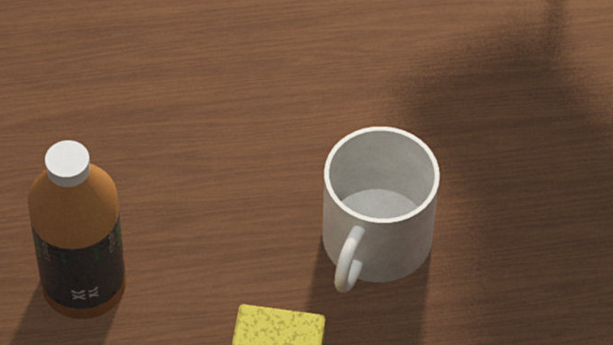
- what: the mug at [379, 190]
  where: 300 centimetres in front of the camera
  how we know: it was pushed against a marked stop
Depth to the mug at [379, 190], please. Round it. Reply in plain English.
The camera is 300 centimetres from the mug at [379, 190].
